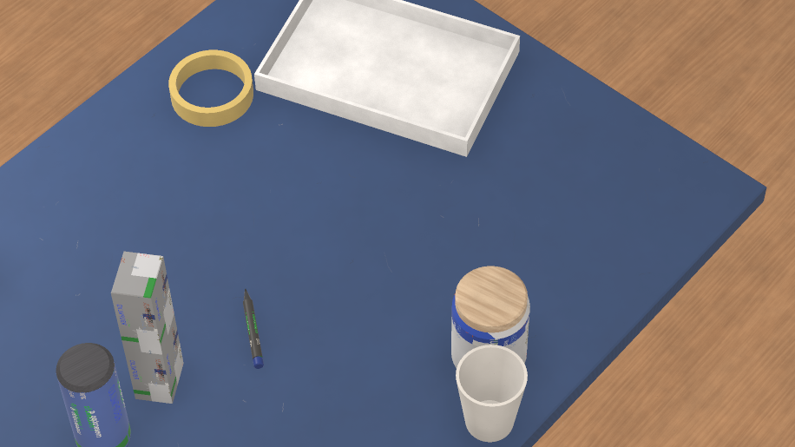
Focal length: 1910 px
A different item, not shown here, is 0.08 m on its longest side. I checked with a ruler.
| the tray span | 0.26 m |
